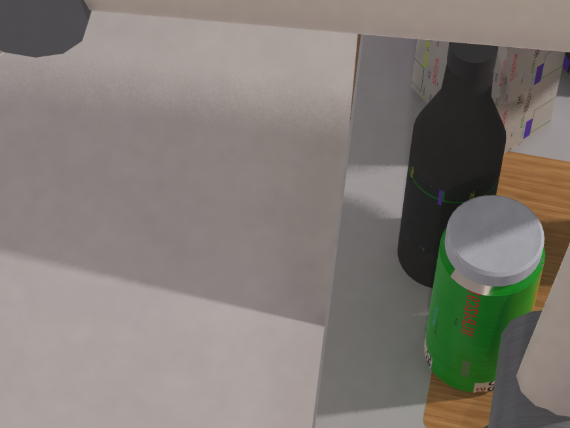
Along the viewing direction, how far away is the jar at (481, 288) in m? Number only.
1.4
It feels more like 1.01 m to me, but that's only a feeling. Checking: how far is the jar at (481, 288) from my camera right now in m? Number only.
1.4
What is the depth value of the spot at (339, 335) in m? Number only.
1.53
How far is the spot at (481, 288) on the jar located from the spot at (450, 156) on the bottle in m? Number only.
0.09
